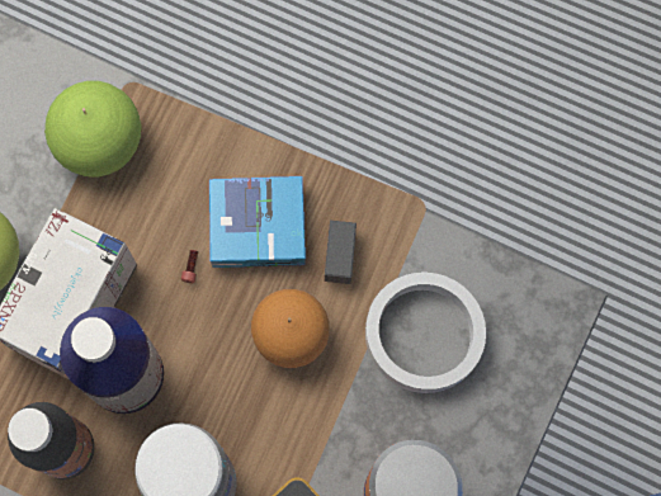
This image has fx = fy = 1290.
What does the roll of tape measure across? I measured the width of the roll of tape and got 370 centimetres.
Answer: About 9.5 centimetres, going by the photo. Is 370 centimetres a typo?
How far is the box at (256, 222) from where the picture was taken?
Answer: 108.9 centimetres
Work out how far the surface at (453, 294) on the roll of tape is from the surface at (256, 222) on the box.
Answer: 17.2 centimetres
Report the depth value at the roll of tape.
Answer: 105.9 centimetres
